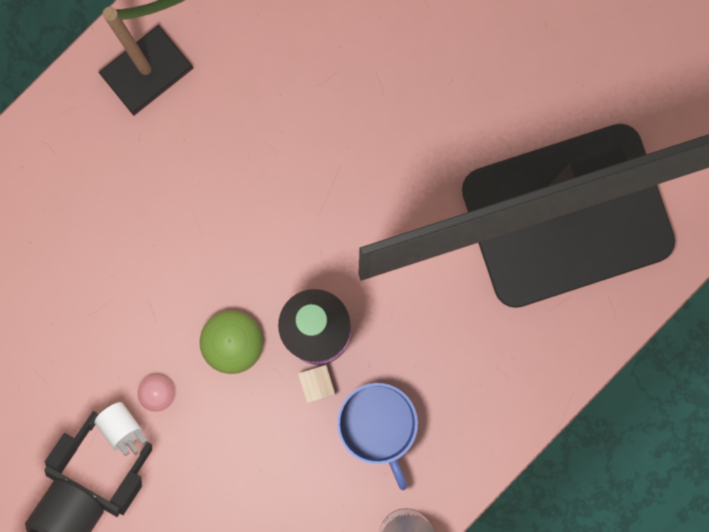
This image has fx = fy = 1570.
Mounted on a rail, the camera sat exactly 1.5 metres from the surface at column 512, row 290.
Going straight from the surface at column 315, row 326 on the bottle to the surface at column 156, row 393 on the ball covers 0.3 metres.
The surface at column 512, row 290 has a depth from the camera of 1.5 metres.
